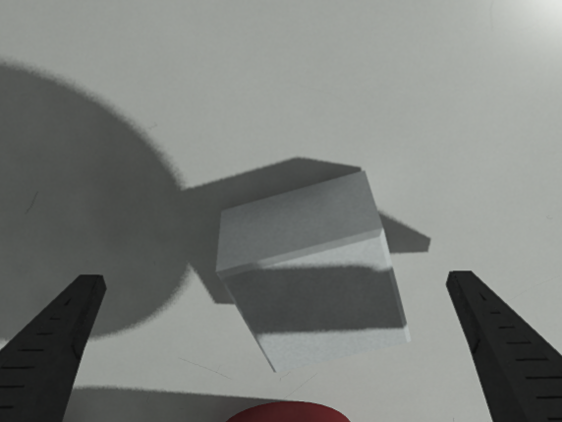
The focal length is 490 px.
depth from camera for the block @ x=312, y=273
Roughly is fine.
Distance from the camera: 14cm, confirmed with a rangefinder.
14cm
